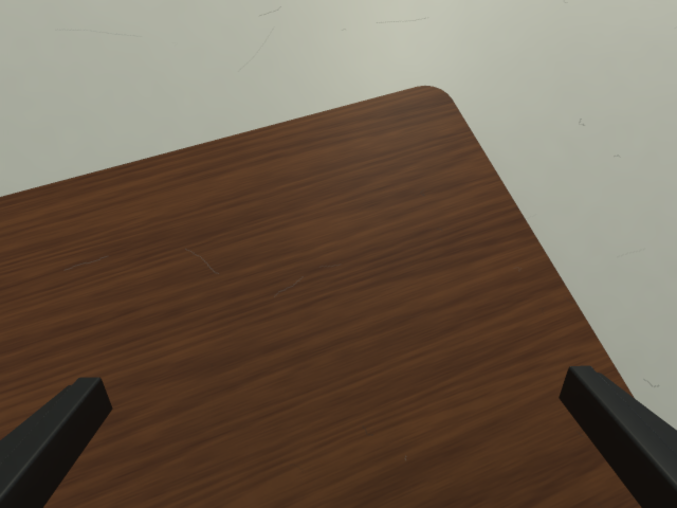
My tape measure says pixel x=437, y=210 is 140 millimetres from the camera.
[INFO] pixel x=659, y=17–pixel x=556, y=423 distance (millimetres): 219
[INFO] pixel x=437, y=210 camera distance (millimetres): 140
